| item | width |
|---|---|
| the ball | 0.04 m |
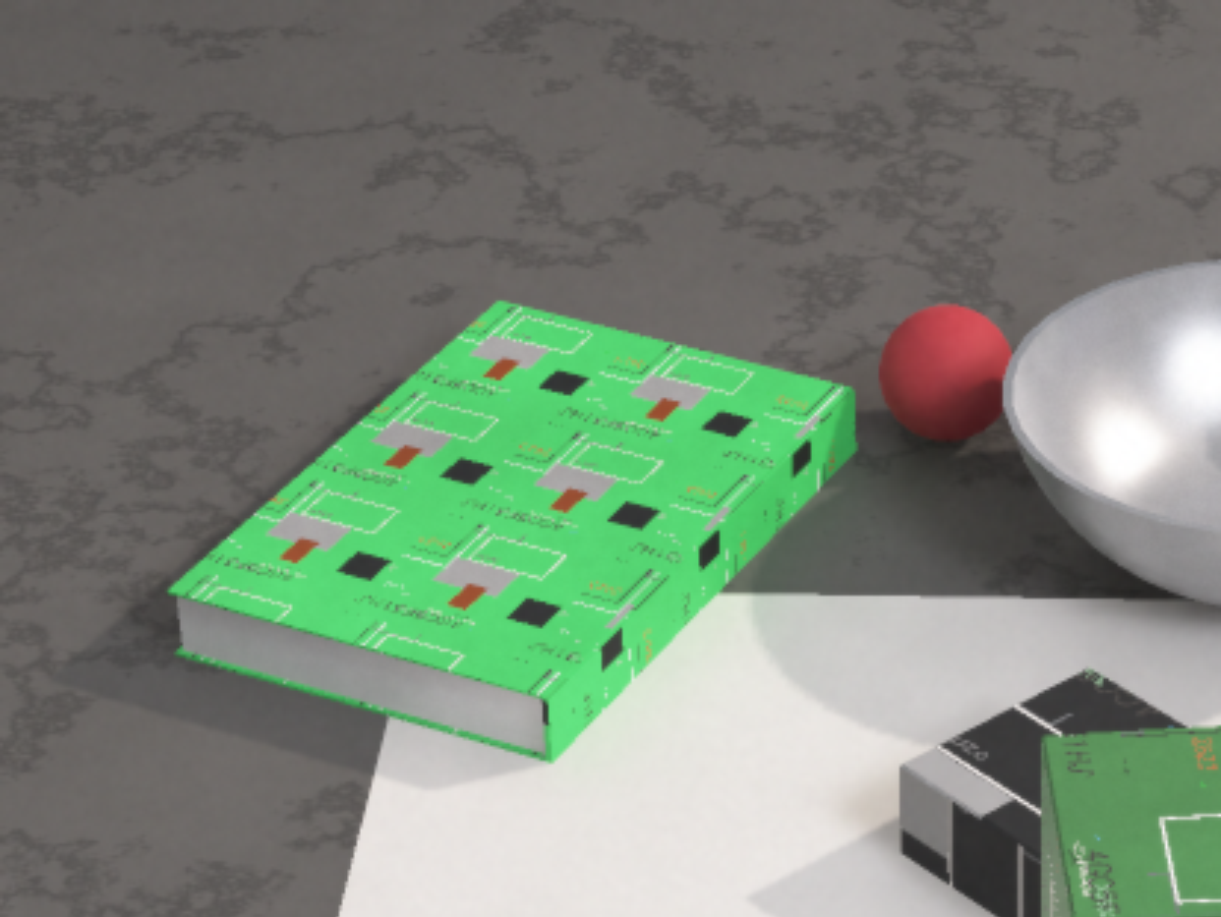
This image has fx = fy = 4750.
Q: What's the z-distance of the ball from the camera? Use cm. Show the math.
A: Physical span = 4.0 cm (given)
Endpoints: (880, 362), (1002, 382)
Span in the image = √((1002 - 880)² + (382 - 362)²) = 124 px
Distance from the camera = focal length × physical span / span in the image = 4750 × 4.0 / 124 = 153.2 cm
